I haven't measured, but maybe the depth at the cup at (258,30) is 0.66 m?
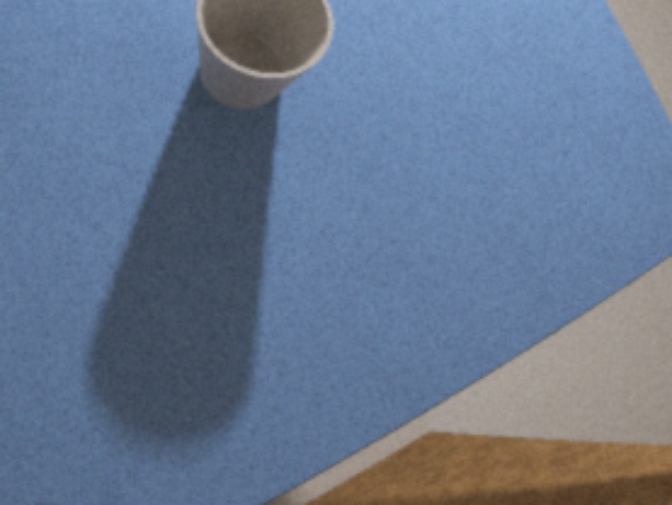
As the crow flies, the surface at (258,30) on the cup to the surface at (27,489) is 0.33 m.
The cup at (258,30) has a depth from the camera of 0.47 m.
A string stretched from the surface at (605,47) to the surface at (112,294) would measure 0.46 m.
